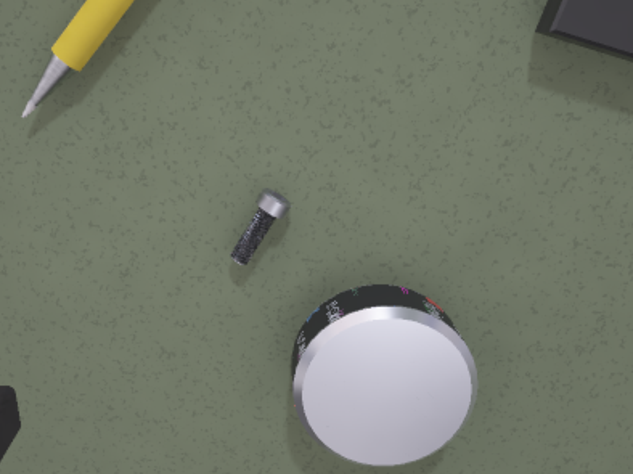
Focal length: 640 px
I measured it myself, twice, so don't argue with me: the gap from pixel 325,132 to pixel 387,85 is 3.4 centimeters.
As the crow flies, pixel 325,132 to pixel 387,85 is 3.4 centimeters.
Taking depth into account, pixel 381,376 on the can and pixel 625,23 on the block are 17.7 centimeters apart.
